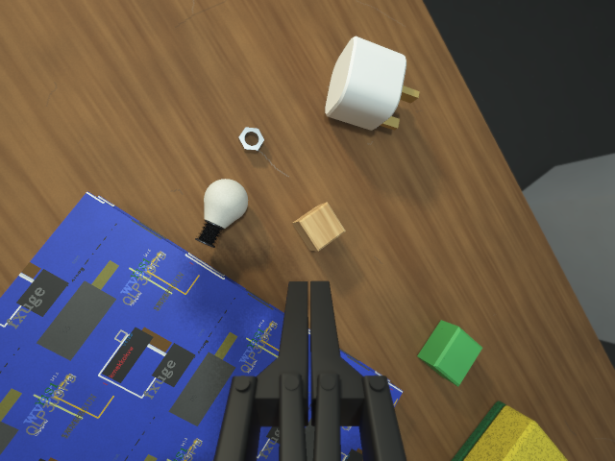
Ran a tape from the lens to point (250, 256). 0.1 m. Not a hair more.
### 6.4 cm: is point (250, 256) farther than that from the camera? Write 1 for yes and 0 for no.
1

